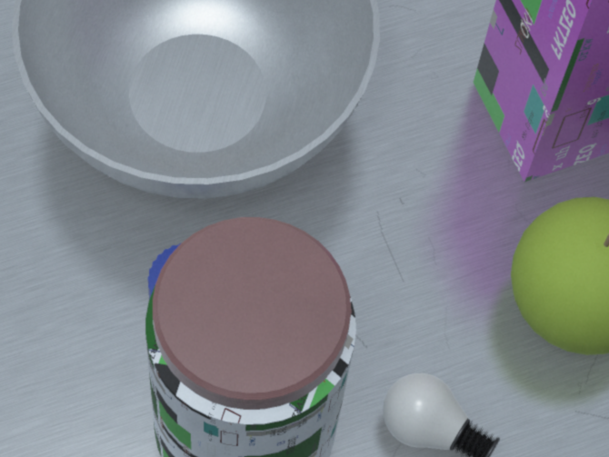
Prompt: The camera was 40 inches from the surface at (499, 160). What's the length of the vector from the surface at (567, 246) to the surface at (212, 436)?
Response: Straight line: 9.2 inches.

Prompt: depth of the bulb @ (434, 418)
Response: 35.5 inches from the camera.

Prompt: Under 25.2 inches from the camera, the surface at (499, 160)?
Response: No.

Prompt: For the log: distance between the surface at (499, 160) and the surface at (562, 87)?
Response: I get 4.5 inches.

